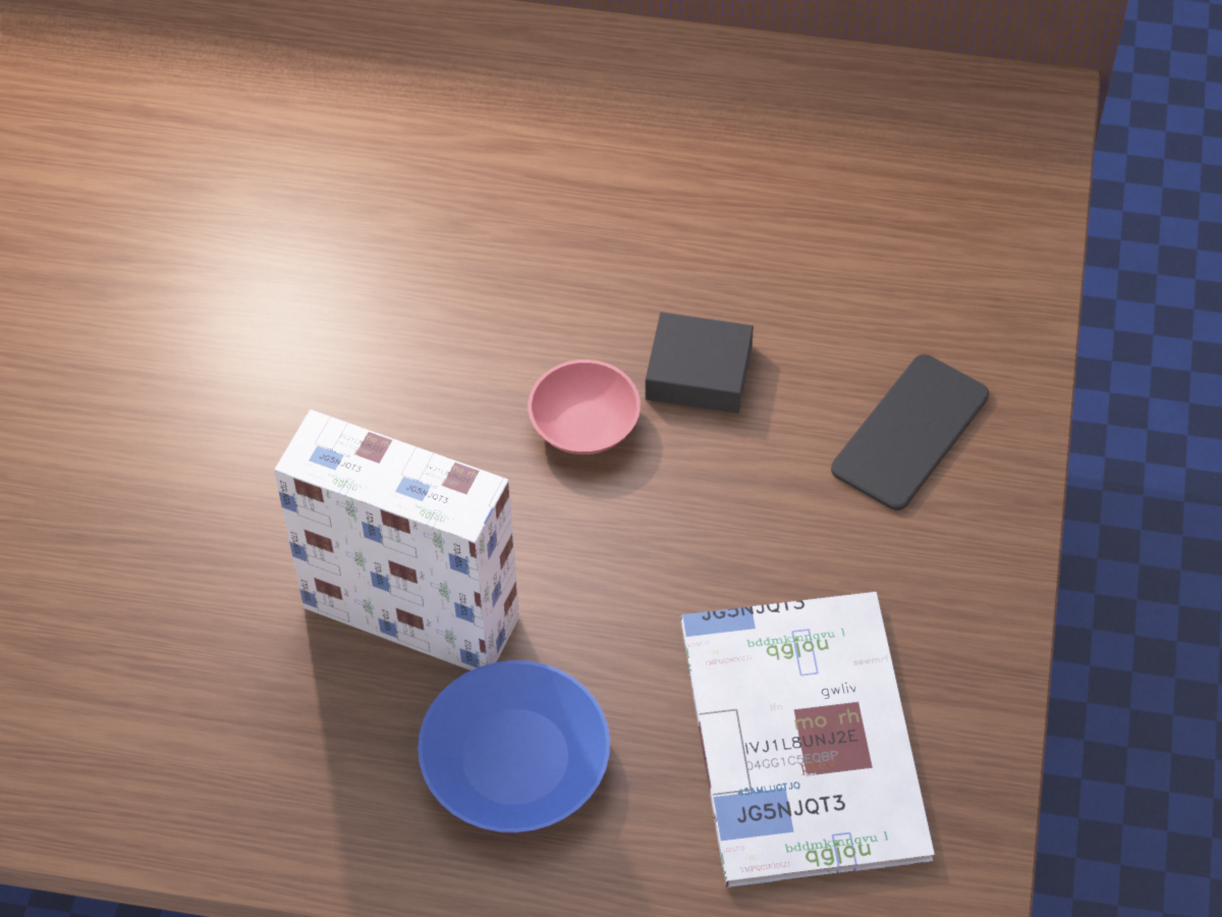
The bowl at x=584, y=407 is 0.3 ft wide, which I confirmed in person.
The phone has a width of 0.2 ft.
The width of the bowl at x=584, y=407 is 0.3 ft.
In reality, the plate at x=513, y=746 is 0.5 ft wide.
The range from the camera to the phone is 6.8 ft.
